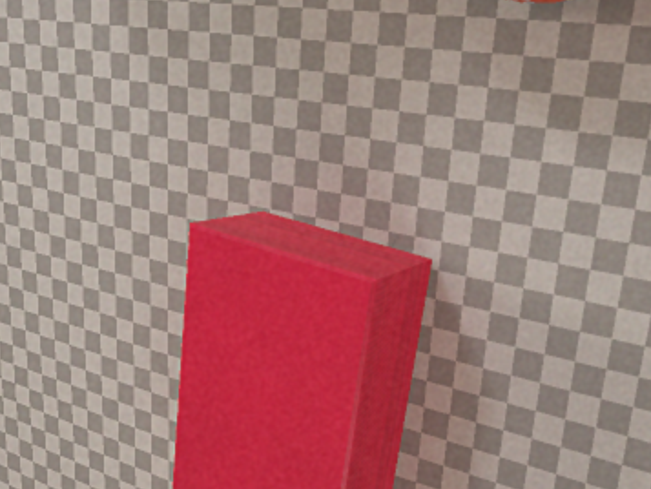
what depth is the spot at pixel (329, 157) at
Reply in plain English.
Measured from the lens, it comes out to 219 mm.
It's 219 mm away.
